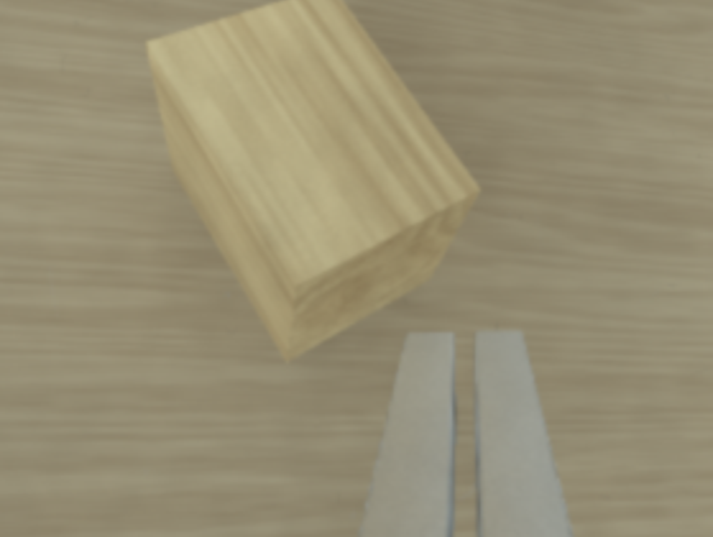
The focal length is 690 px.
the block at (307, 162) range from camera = 134 mm
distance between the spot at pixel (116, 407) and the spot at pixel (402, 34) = 131 mm
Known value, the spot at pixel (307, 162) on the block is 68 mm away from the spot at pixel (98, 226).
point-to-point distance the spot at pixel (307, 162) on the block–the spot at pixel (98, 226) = 68 mm
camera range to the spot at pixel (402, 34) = 212 mm
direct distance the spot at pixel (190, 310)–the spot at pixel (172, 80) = 57 mm
